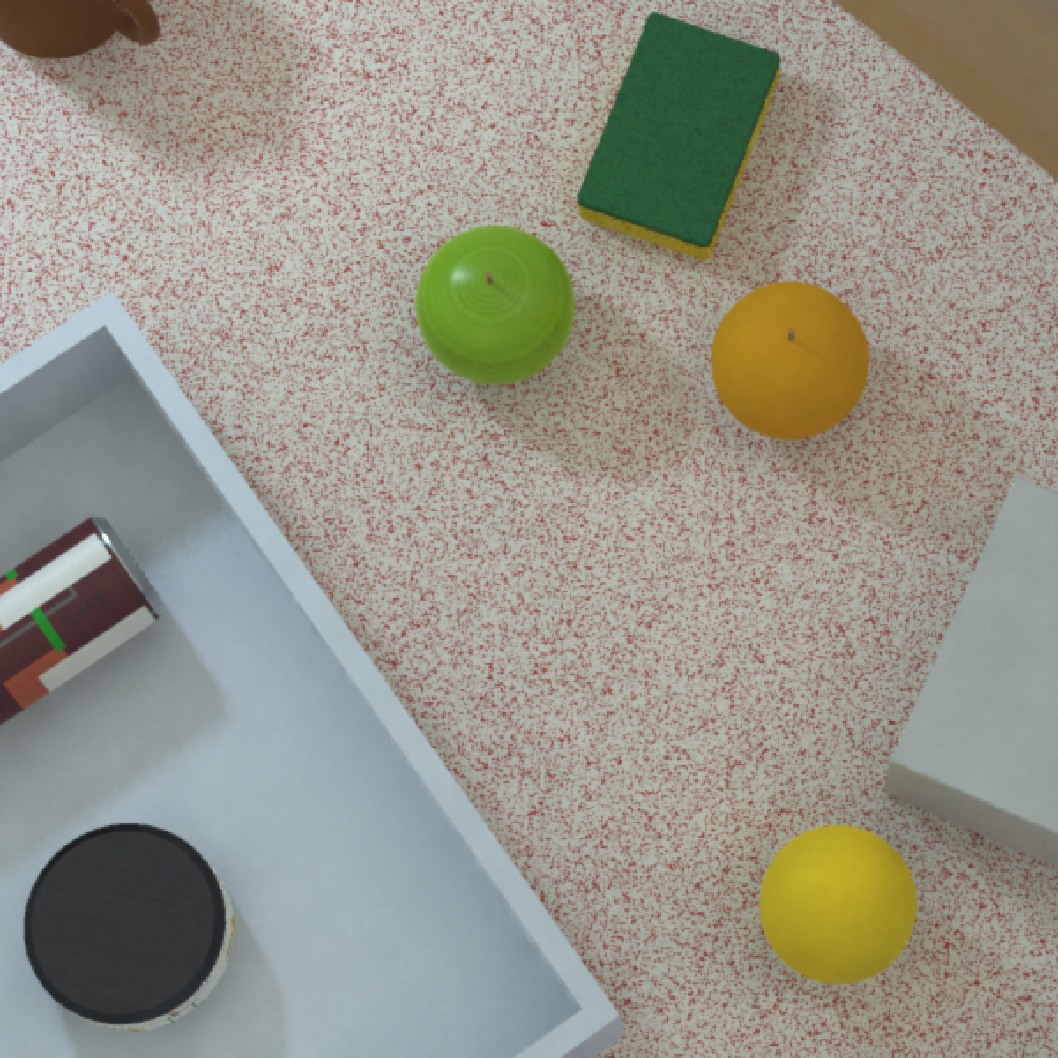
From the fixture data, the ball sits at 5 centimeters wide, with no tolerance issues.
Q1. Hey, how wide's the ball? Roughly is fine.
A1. 5 centimeters

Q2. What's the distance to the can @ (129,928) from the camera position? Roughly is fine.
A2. 111 centimeters

